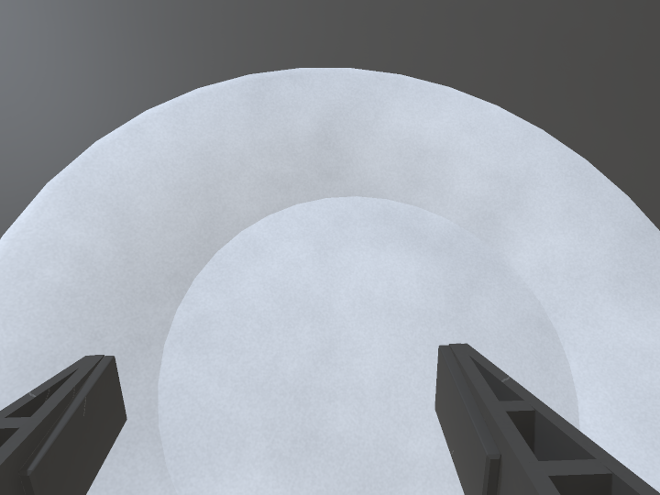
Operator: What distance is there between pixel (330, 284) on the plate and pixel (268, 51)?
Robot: As the crow flies, pixel (330, 284) on the plate to pixel (268, 51) is 10.7 cm.
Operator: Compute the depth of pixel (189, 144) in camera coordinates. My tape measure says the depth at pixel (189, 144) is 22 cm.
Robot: The camera is separated from pixel (189, 144) by 22 cm.
